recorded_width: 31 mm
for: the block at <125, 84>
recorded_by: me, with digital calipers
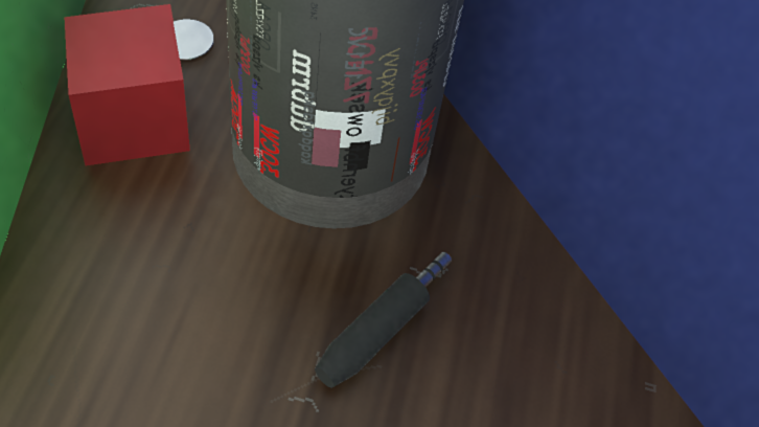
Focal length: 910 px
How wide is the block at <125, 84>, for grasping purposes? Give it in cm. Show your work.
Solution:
True size = 3.1 cm, as given
So the width is 3.1 cm.
